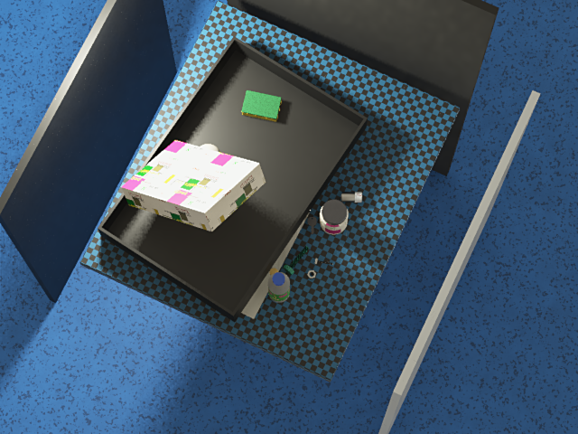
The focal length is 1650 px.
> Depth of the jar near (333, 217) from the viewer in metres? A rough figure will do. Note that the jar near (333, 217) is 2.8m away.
2.8m
